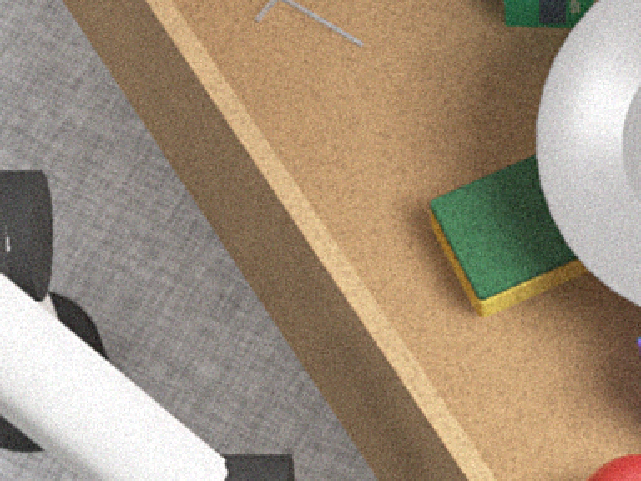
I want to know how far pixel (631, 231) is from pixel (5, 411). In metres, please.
0.352 meters
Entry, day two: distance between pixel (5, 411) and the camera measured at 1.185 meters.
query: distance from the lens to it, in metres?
1.185 meters
